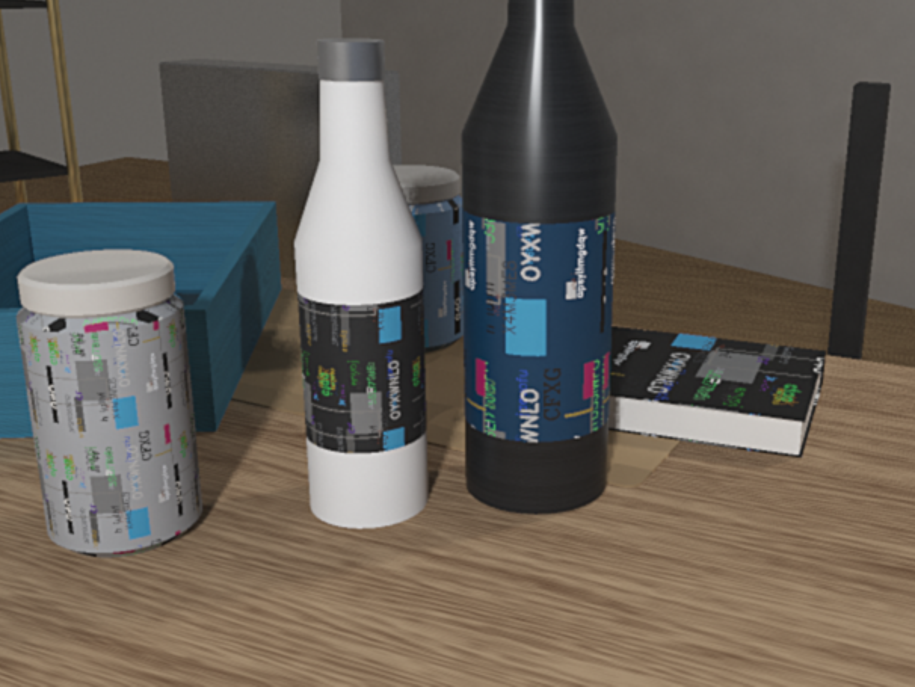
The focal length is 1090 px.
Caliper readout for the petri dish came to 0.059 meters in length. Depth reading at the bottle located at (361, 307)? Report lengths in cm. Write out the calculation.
Physical span ≈ 23.3 cm
Edges: (352, 37), (366, 528)
Span in the image = sqrt((366 - 352)^2 + (528 - 37)^2) = 491 px
Distance = focal length * physical span / span in the image = 1090 * 23.3 / 491 = 51.7 cm
